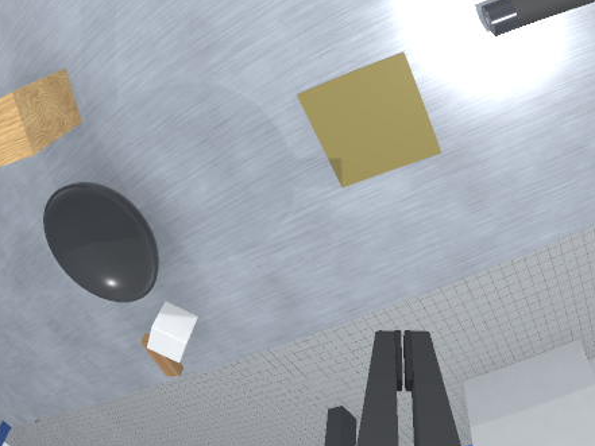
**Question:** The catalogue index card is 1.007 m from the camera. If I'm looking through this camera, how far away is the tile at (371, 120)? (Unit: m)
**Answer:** 0.272

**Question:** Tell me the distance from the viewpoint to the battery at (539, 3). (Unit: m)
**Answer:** 0.193

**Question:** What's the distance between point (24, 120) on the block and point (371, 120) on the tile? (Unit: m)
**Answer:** 0.241

